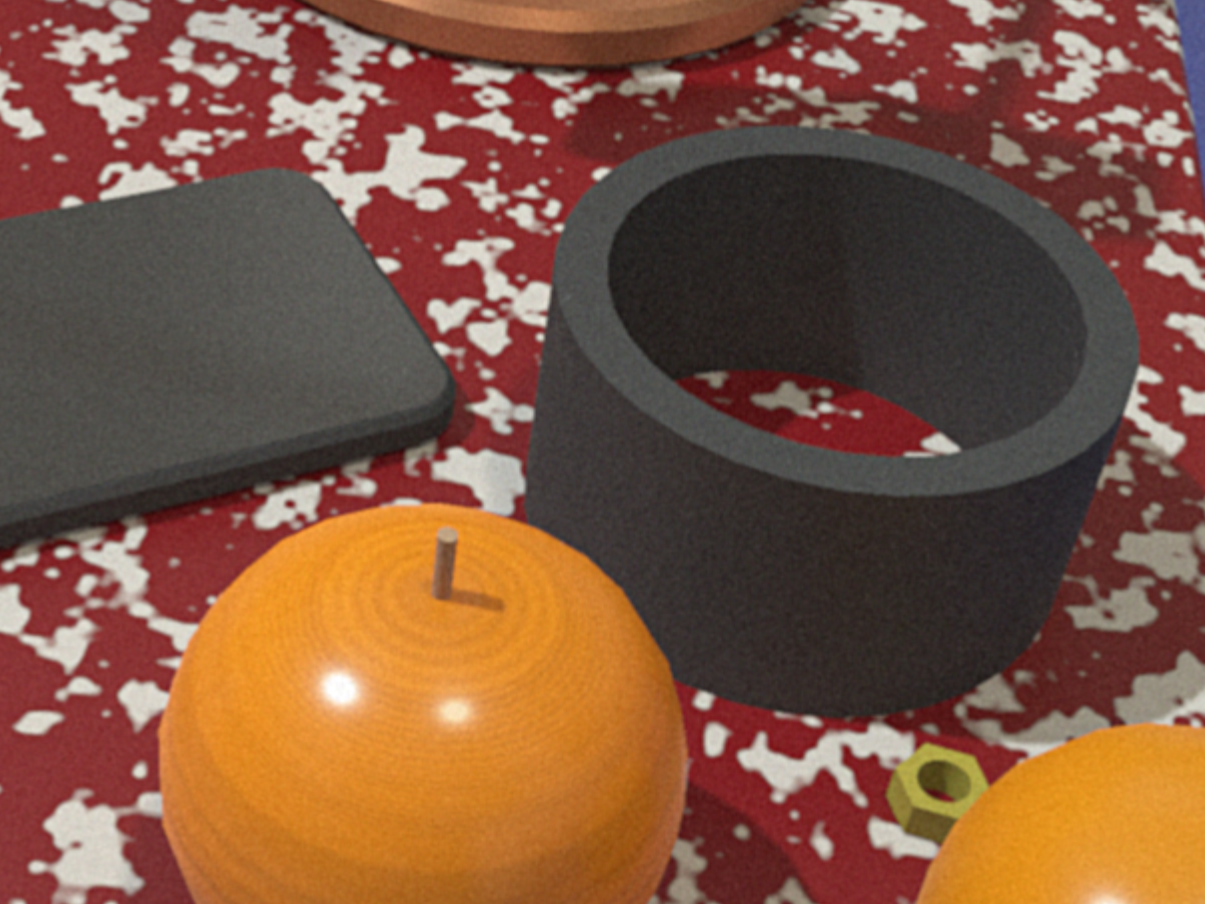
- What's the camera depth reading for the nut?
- ~34.5 cm
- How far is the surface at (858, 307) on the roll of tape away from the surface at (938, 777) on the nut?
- ~9.7 cm
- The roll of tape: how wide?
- ~8.7 cm
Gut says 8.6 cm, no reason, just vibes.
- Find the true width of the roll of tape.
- ~8.7 cm
